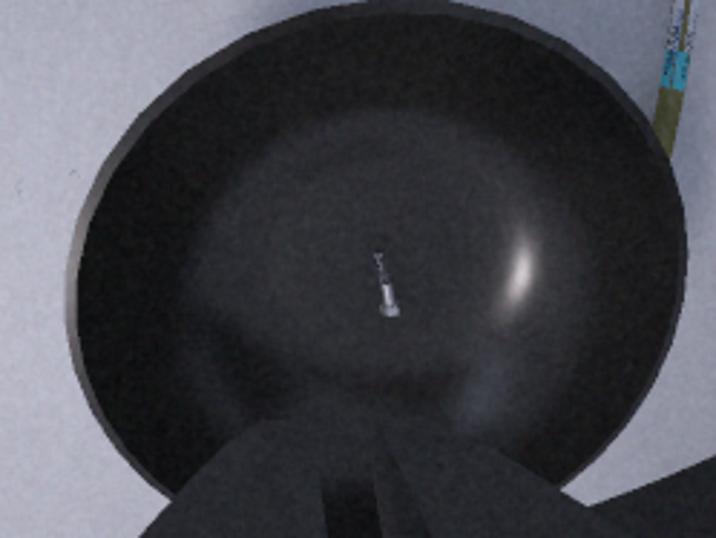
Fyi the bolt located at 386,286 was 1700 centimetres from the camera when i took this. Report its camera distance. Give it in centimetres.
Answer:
That 1700 centimetres doesn't fit this picture. I'd estimate 19.9 centimetres.
